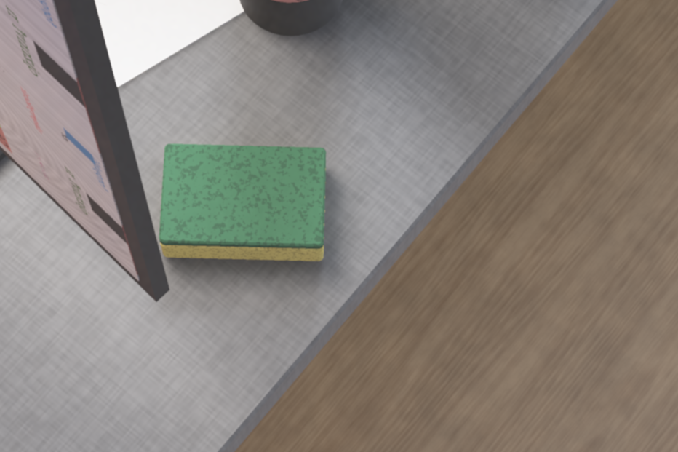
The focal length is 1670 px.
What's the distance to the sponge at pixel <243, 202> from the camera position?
86.8cm

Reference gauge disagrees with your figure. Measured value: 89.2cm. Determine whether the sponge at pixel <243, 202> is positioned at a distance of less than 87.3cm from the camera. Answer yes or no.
no

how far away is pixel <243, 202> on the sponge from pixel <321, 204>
4.2cm

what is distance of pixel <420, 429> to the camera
153.7cm

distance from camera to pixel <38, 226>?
91.4cm

